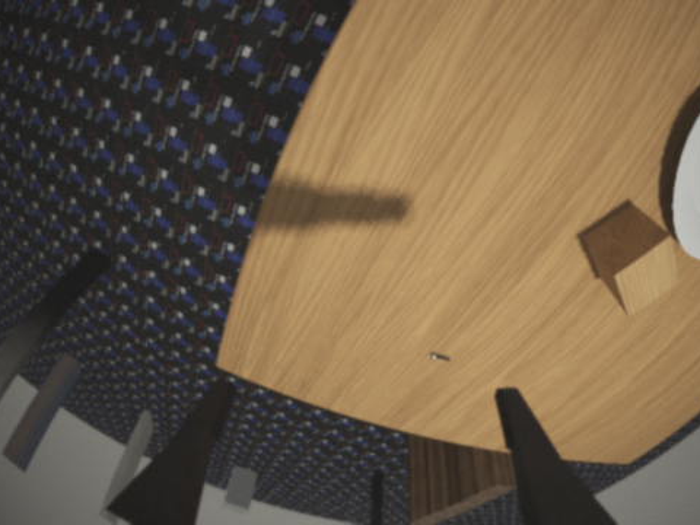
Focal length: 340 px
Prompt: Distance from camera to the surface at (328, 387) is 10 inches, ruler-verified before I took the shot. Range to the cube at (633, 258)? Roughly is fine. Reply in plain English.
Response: In camera coordinates, the cube at (633, 258) has a depth of 5 inches.

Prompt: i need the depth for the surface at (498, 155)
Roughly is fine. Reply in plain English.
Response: The distance between the lens and the surface at (498, 155) is 6 inches.

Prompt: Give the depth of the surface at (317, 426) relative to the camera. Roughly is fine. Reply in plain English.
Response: The surface at (317, 426) is at a depth of 66 inches.

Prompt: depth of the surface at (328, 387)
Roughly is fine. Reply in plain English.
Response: The camera is separated from the surface at (328, 387) by 10 inches.

